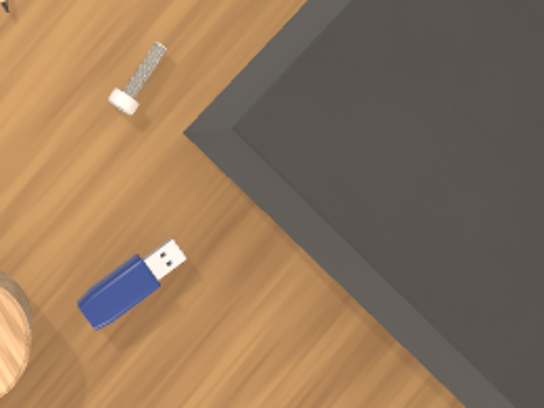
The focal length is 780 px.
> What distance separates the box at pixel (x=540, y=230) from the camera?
around 215 mm
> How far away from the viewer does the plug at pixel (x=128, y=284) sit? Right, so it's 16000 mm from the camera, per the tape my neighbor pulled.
16000 mm can't be right. It looks like about 246 mm.
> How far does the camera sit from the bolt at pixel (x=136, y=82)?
around 248 mm
